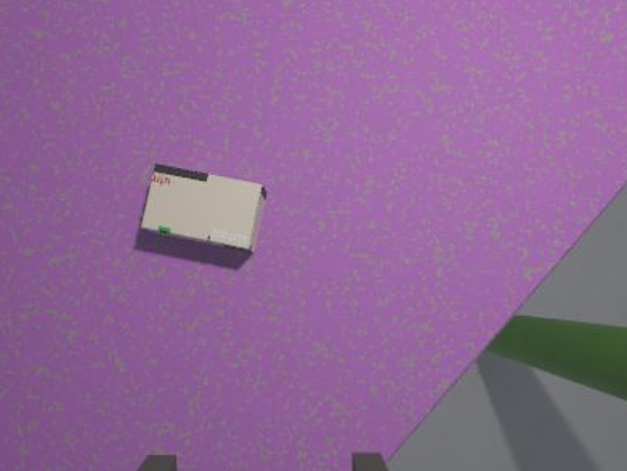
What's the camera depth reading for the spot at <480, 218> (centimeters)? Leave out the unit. 29.7
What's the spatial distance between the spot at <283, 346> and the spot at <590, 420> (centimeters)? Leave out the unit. 113.6
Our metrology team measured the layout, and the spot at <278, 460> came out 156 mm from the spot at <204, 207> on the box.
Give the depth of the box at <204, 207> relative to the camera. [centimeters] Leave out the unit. 27.8
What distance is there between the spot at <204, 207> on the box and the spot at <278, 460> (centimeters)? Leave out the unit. 15.6
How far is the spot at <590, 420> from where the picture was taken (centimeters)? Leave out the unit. 113
